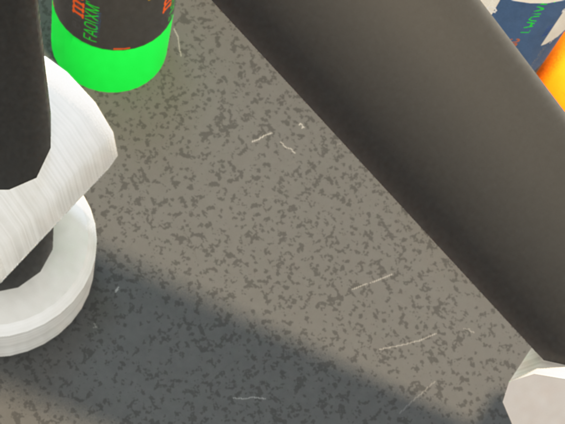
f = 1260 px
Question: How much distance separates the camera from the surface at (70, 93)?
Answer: 48.7 centimetres

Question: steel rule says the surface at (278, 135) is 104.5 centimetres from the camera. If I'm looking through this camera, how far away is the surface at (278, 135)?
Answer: 104.5 centimetres

